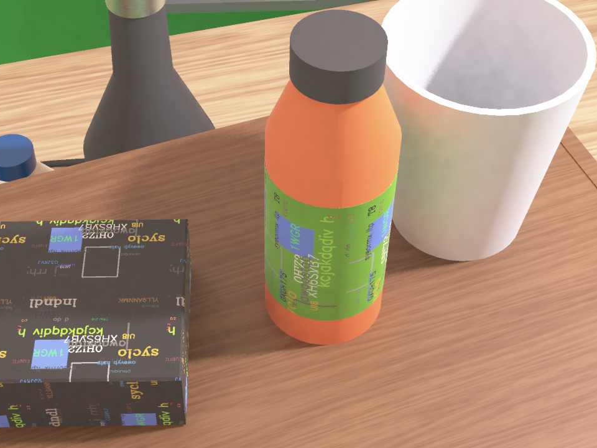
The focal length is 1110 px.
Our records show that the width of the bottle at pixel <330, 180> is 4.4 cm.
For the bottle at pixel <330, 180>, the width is 4.4 cm.
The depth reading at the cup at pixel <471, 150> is 39.2 cm.
